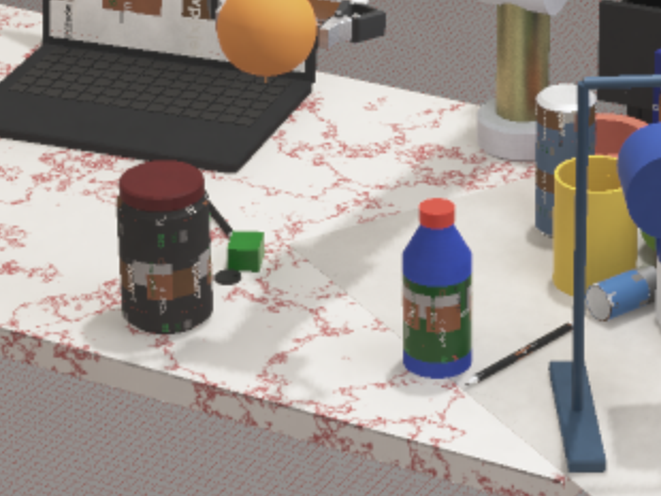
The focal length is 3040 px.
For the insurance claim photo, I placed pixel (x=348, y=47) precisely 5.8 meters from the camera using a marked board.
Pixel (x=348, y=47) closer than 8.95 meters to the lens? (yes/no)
Yes
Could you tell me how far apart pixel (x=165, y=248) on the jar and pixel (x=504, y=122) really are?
~0.55 meters
